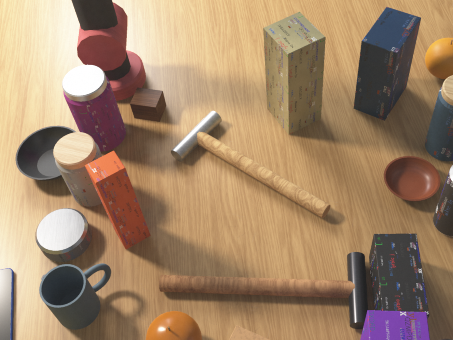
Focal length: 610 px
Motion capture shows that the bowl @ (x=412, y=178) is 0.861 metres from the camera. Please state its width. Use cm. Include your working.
Distance ≈ 86.1 cm (your figure)
Edge pixels: (383, 173), (439, 184)
Span in pixels = √((439 − 383)² + (184 − 173)²) = 57 px
Real span = distance × span in pixels / focal length = 86.1 × 57 / 610 = 8.0 cm
